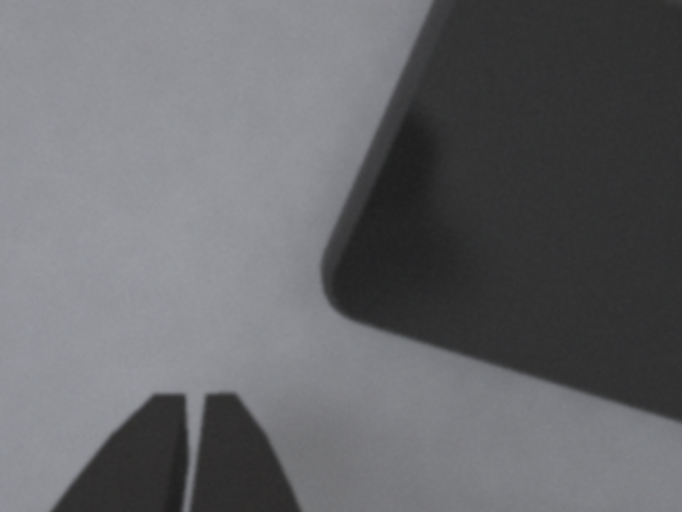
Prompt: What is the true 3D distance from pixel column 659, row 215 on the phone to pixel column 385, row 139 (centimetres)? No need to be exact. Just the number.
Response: 6

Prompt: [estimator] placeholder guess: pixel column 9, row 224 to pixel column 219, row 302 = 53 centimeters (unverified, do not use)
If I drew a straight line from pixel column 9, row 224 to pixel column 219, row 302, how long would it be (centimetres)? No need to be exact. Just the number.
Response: 5

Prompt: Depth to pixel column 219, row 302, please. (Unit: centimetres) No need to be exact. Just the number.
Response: 14

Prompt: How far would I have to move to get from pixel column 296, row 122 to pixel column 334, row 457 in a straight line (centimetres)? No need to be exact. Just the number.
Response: 8

